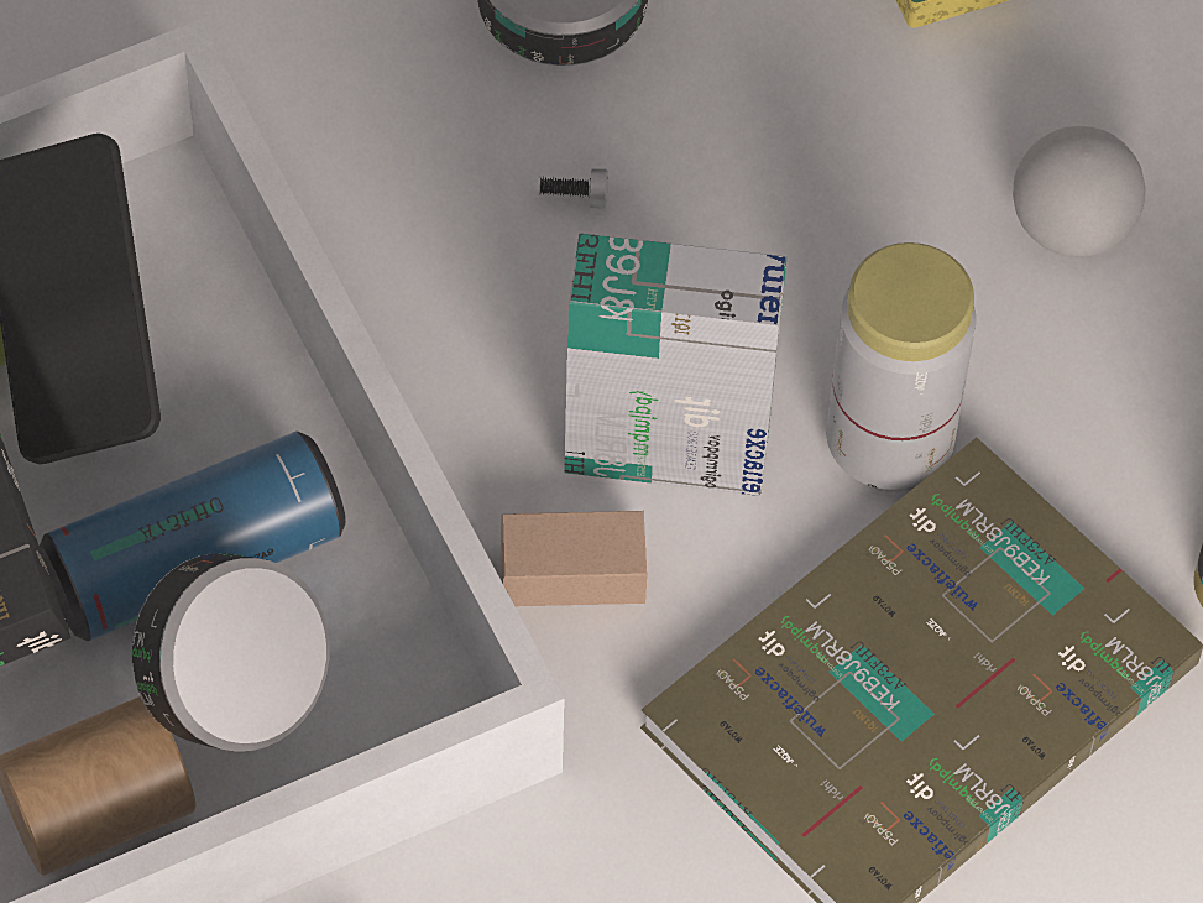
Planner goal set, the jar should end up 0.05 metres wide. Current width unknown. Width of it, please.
About 0.06 metres
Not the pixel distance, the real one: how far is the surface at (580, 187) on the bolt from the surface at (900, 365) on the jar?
About 0.24 metres
